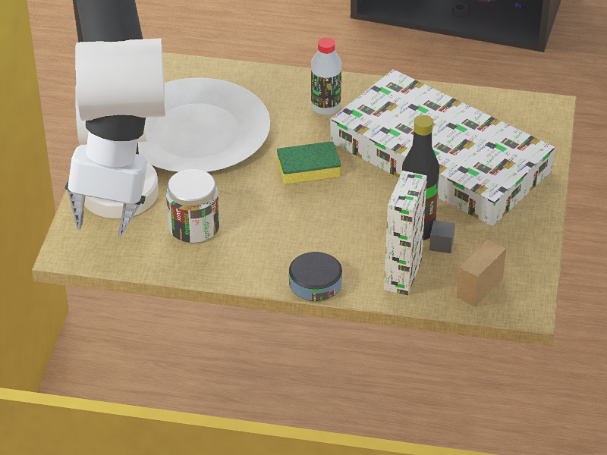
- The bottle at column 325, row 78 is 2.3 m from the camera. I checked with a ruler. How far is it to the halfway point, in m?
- That would be 1.15 m.
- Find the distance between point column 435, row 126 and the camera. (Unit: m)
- It's 2.26 m away.
